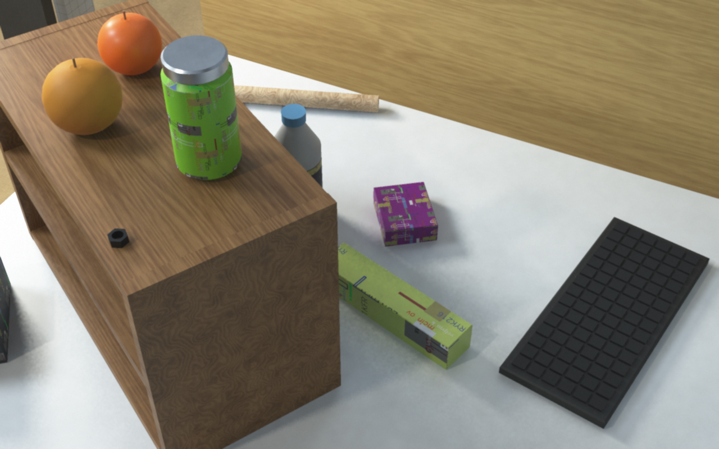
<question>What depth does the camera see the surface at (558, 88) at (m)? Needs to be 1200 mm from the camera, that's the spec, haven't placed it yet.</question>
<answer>1.426 meters</answer>
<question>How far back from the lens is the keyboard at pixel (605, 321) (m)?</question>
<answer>1.147 meters</answer>
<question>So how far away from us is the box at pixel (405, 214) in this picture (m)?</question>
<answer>1.26 meters</answer>
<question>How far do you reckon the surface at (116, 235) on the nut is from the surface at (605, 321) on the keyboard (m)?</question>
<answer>0.584 meters</answer>
